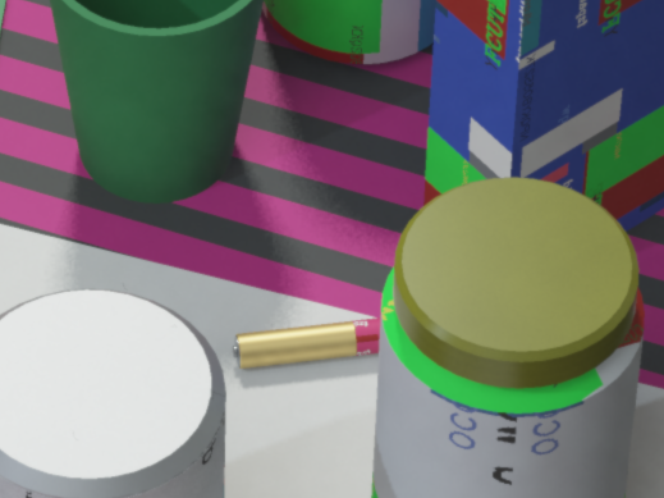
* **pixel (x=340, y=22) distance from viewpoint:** 1.64 meters
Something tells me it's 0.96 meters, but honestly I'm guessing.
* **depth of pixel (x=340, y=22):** 1.64 meters
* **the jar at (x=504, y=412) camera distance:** 1.42 meters
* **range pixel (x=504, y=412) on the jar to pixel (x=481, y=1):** 0.15 meters
